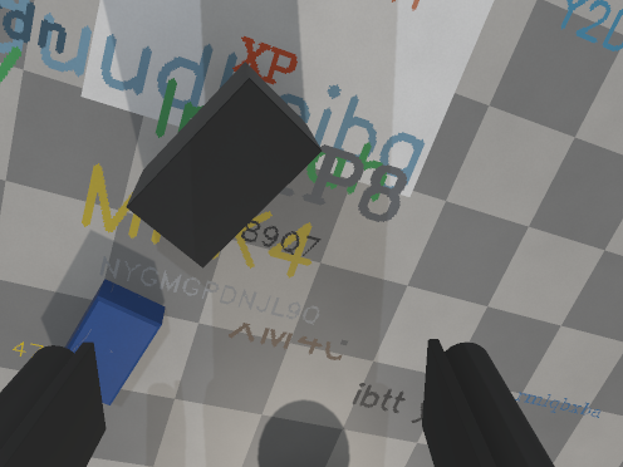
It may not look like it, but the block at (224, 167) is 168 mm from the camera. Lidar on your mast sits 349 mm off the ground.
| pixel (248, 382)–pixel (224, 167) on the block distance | 115 mm |
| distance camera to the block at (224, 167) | 168 mm |
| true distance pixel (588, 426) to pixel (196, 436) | 194 mm |
